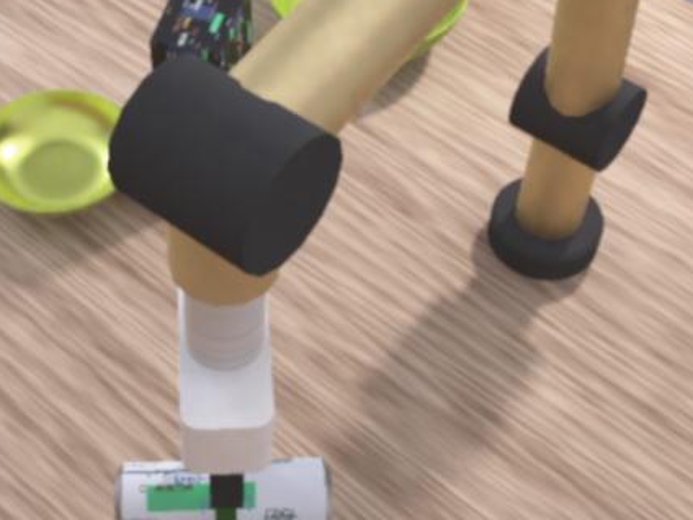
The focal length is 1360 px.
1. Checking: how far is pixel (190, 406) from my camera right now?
Around 27.2 inches.
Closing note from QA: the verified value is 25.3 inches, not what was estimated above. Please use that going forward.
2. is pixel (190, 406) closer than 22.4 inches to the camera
Nope.
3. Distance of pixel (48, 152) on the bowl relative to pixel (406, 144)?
Around 12 inches.
